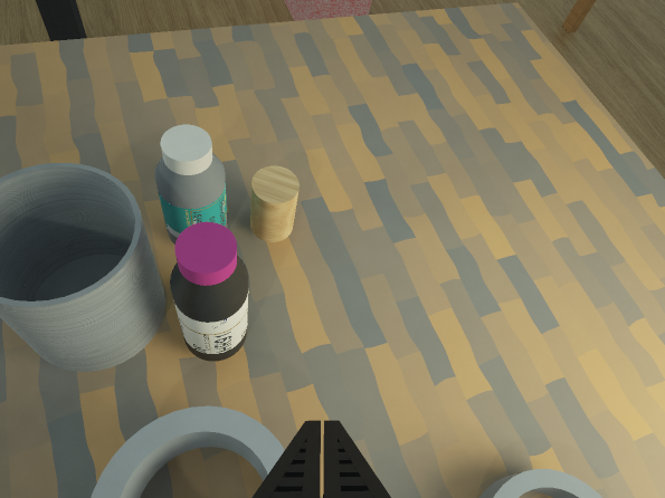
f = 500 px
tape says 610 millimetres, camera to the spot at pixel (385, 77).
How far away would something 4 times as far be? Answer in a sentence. That would be 2440 millimetres.
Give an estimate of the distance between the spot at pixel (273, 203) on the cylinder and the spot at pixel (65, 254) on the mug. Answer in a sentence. It comes to 173 millimetres.
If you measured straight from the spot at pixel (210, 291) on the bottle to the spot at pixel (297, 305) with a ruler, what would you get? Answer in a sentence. It comes to 138 millimetres.
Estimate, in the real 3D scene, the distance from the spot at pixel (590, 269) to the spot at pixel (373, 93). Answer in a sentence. It comes to 313 millimetres.
